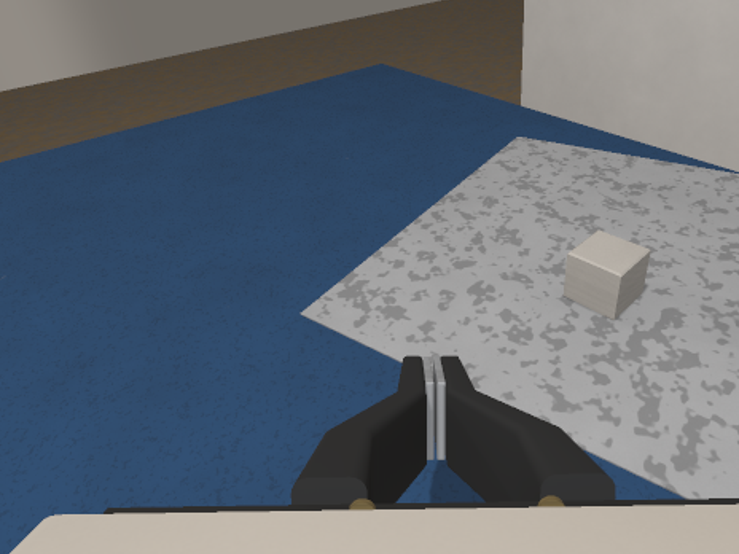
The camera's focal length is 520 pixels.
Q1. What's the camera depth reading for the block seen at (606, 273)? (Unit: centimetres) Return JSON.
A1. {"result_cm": 25.9}

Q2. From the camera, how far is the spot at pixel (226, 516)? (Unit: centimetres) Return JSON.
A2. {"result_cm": 9.3}

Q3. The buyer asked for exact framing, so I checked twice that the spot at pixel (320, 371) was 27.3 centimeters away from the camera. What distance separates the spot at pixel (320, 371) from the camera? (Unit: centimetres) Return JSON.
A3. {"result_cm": 27.3}

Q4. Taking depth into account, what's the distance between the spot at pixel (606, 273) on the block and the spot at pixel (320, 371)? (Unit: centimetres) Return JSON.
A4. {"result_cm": 15.4}

